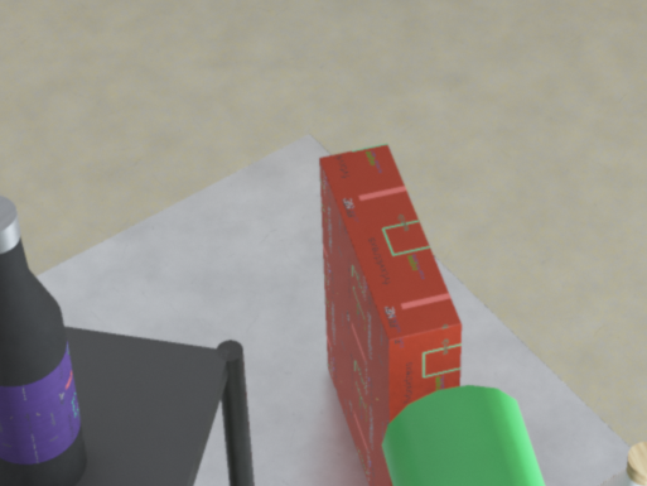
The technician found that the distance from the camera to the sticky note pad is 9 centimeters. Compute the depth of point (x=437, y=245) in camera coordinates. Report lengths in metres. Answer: Roughly 3.2 metres from the viewpoint.
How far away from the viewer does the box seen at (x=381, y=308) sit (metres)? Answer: Depth: 1.8 metres.
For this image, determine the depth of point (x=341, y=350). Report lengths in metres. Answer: The depth is 2.03 metres.
